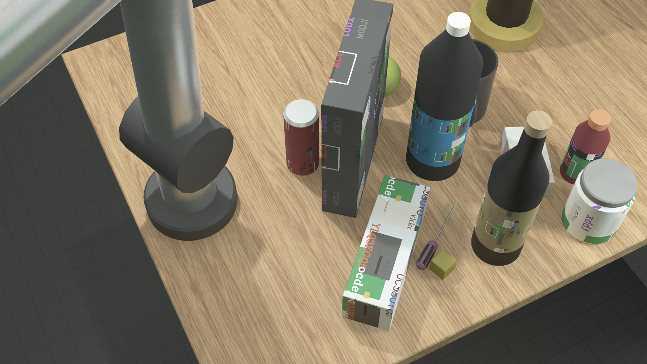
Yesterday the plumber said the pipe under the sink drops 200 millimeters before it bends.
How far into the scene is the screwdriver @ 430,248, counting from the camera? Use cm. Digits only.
122.4
